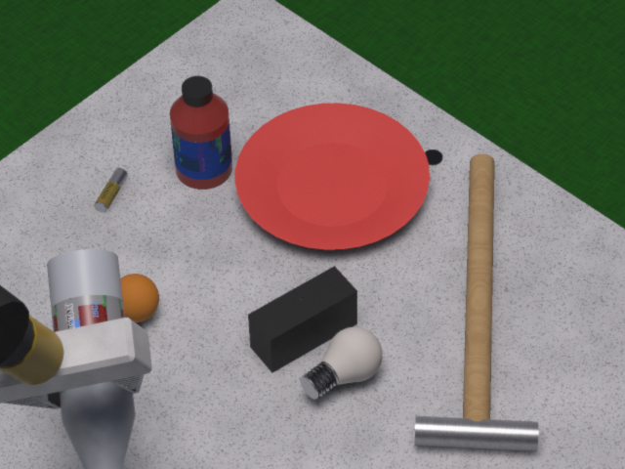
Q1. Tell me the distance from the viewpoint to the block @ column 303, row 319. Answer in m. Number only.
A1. 1.85

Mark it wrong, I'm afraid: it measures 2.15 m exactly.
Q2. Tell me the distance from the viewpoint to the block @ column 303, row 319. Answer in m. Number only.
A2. 2.15

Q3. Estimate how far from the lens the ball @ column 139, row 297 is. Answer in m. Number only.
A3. 2.19

